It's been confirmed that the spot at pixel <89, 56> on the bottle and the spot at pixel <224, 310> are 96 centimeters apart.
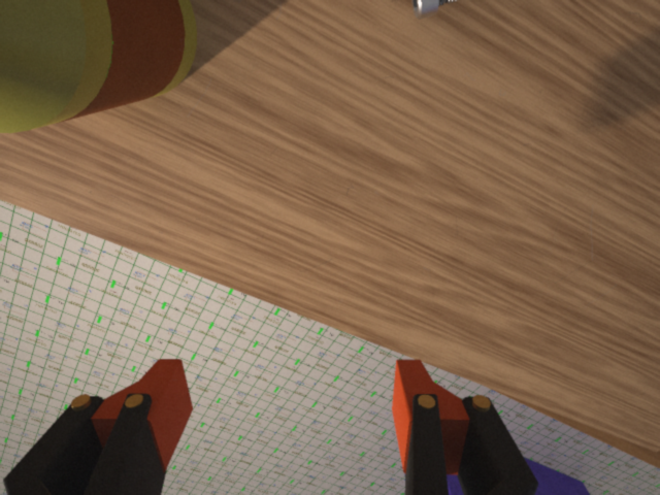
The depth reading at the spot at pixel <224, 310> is 98.2 centimeters.
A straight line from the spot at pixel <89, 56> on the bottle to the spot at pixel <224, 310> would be 96 centimeters long.
